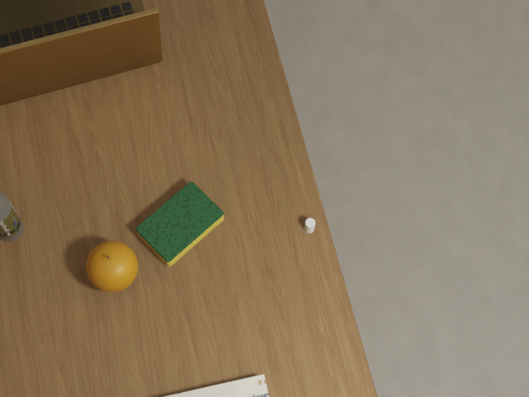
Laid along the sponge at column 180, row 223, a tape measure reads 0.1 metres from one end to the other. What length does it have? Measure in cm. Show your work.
Actual size = 10.0 cm, as given
There's nothing to calculate: the length is 10.0 cm.
